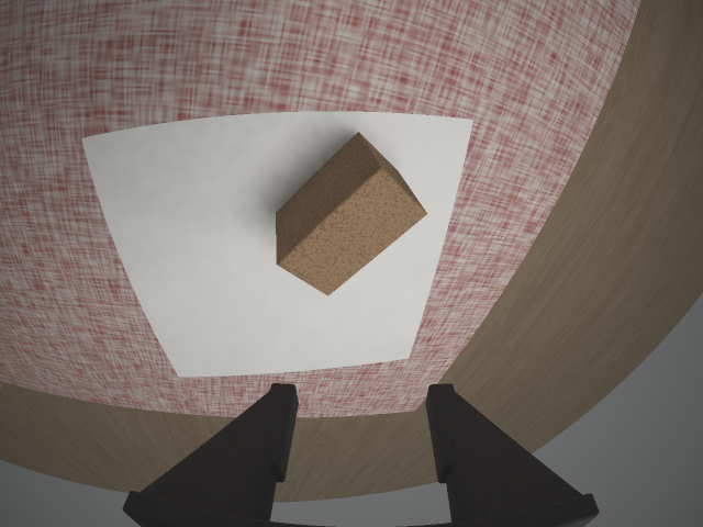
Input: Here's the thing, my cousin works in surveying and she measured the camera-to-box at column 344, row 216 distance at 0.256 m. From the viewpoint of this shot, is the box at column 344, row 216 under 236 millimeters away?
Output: No.
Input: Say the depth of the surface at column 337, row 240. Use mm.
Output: 269
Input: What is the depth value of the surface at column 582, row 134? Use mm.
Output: 333
